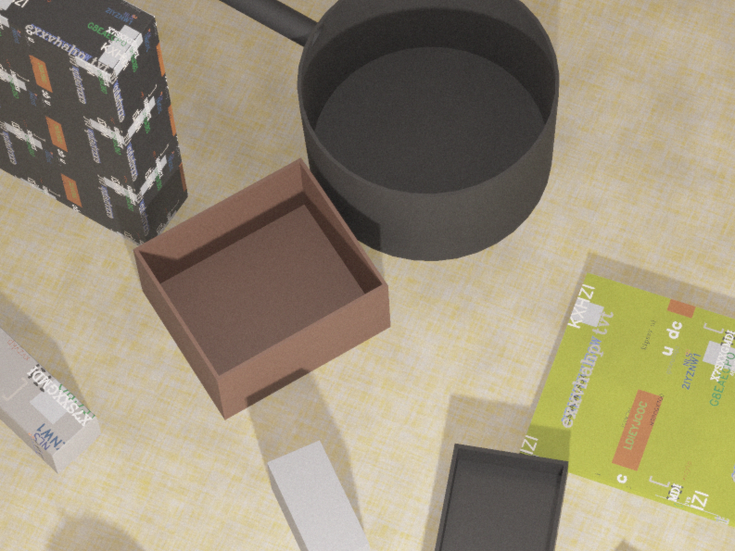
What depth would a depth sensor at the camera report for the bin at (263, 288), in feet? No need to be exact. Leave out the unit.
8
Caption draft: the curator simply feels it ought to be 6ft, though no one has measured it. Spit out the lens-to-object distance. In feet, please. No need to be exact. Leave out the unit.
8
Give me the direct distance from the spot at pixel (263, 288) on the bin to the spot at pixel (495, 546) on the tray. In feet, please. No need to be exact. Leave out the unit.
1
